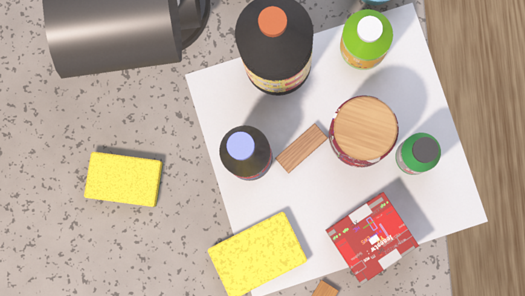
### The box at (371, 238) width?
8.6 cm.

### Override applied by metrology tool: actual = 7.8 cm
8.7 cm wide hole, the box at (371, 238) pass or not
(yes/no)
Yes.

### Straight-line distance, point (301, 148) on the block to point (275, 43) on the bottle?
25.4 cm.

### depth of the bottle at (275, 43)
108.3 cm.

